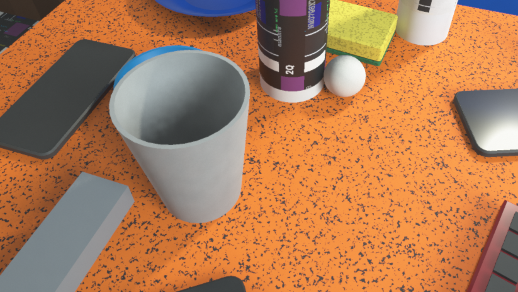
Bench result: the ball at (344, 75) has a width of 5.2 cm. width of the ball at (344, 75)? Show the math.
True span ≈ 5.2 cm (as stated)
So the width is 5.2 cm.
